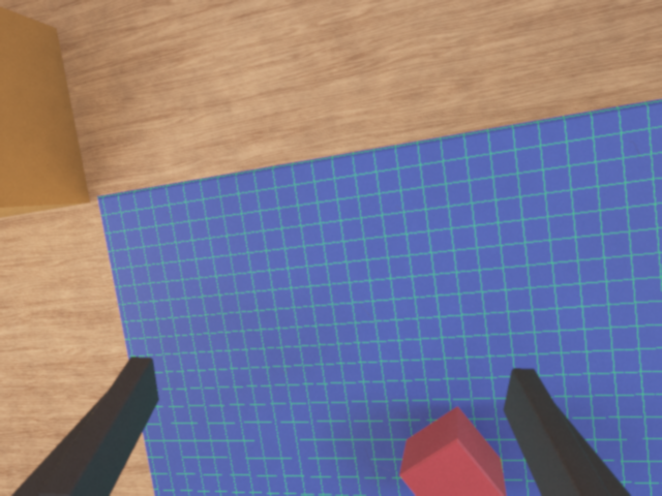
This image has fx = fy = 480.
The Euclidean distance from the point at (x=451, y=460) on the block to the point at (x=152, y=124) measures 124.3 cm.
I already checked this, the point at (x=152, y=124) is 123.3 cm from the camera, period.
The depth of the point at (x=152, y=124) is 123.3 cm.
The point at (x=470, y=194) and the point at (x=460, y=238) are 1.7 cm apart.
